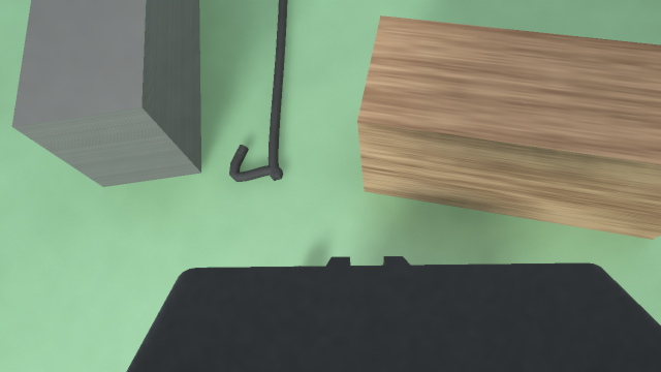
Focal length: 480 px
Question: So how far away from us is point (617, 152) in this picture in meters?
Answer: 0.164 m.

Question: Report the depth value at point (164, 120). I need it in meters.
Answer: 0.218 m.

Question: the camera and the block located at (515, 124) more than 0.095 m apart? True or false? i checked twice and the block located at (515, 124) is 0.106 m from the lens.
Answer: True.

